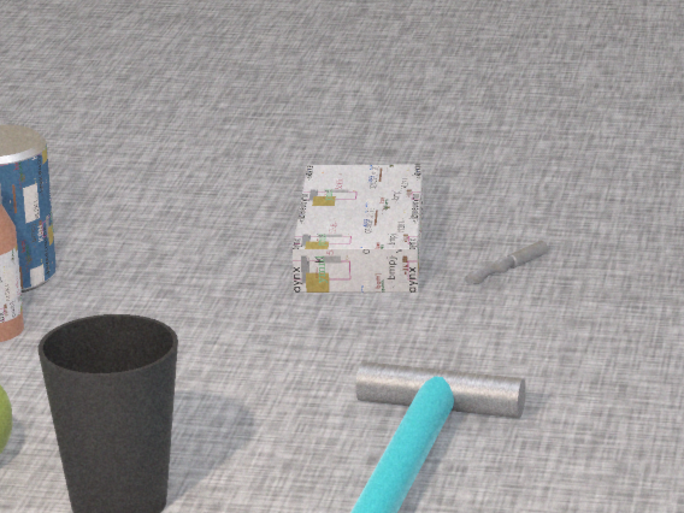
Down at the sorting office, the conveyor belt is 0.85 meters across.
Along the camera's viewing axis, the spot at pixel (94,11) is 2.44 meters out.
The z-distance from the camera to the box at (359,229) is 1.85 meters.
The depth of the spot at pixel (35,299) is 1.83 meters.
